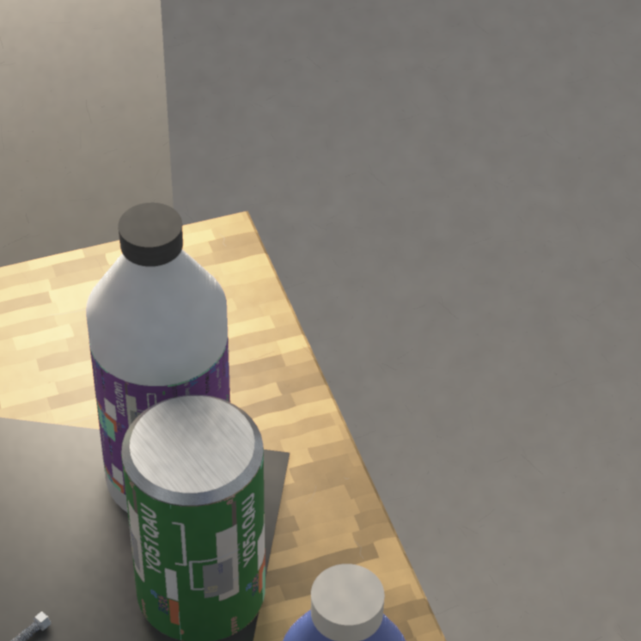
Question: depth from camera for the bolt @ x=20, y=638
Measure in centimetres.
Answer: The camera is 88.8 centimeters from the bolt @ x=20, y=638.

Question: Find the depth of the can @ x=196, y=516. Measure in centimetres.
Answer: Somewhere near 81.3 centimeters.

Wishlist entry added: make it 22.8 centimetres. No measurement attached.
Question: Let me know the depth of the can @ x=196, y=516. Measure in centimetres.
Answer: 81.3 centimeters or so.

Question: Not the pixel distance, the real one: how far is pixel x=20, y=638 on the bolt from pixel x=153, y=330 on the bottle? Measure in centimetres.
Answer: Around 17.5 centimeters, point to point.

